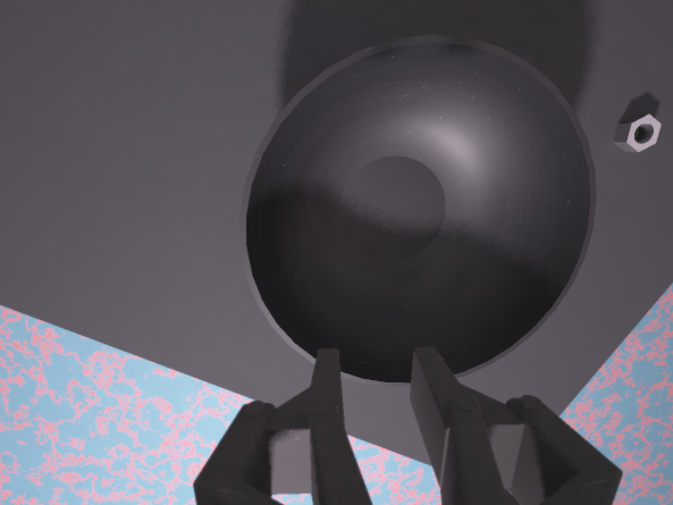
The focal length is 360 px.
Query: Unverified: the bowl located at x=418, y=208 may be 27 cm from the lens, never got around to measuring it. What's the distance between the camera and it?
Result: 23 cm
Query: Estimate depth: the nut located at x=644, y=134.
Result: 23 cm
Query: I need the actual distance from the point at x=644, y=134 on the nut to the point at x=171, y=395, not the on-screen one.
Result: 113 cm
